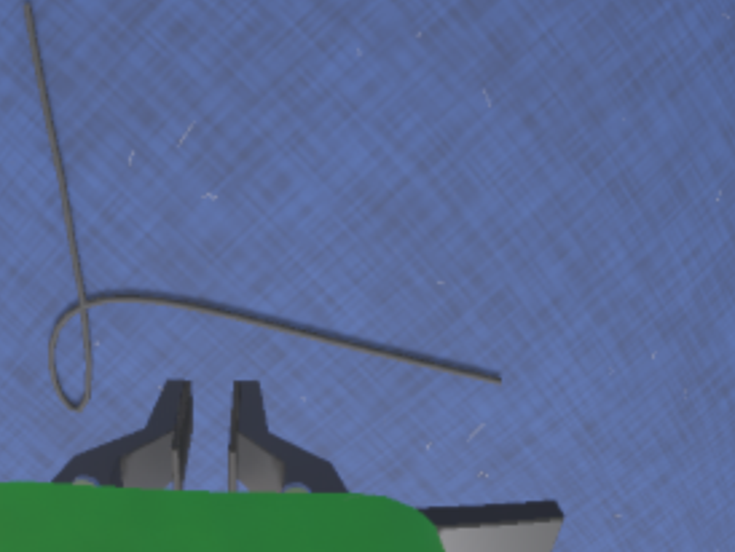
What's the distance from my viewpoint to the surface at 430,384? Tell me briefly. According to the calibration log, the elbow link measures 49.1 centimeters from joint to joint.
I'd say 29.4 centimeters.
